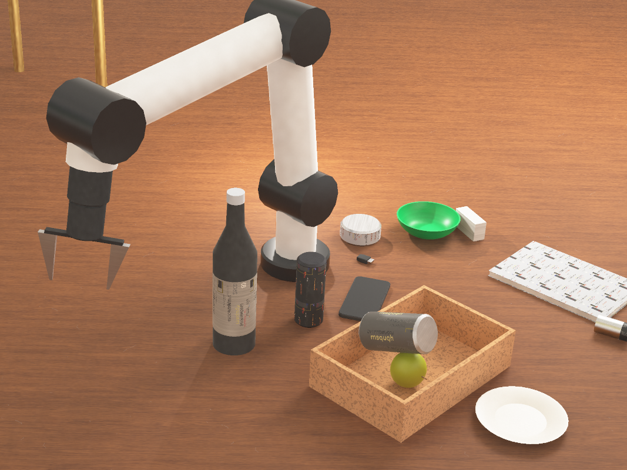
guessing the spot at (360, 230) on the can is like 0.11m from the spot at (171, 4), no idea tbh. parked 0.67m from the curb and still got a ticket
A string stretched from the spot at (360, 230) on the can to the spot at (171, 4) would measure 1.66m.
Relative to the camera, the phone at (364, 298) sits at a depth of 2.11m.
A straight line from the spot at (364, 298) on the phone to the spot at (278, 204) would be 0.24m long.
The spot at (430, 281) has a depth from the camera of 2.19m.
